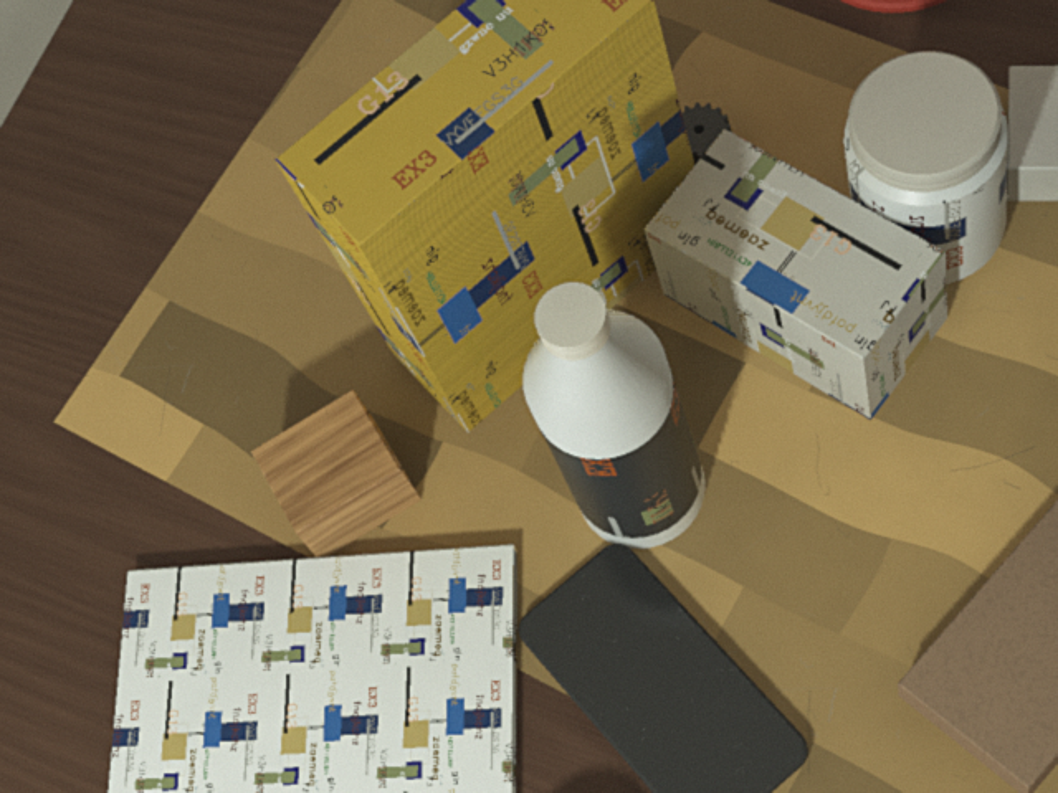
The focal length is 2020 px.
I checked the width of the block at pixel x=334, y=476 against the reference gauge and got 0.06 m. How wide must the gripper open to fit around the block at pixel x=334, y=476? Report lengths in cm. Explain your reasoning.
Physical size = 6.0 cm (your figure)
No estimate is needed, so the answer is 6.0 cm.
